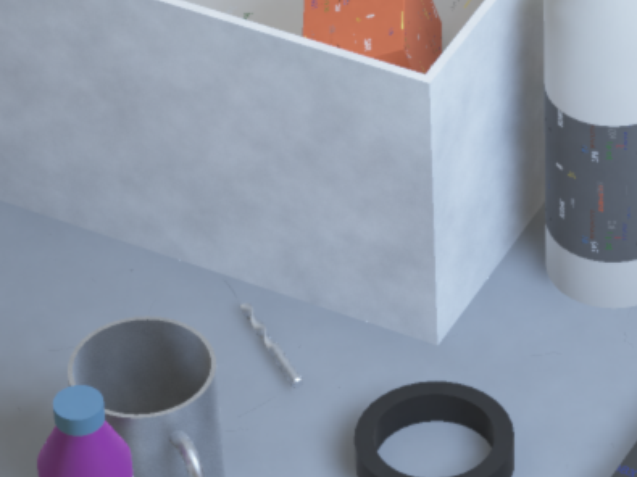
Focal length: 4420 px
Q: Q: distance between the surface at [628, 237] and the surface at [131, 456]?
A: 39 cm
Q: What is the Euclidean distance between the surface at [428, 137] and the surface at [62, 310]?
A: 30 cm
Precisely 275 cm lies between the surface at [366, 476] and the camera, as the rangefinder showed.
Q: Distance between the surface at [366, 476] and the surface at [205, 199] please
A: 24 cm
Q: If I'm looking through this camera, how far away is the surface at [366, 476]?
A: 275 cm
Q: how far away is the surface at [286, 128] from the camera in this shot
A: 280 cm
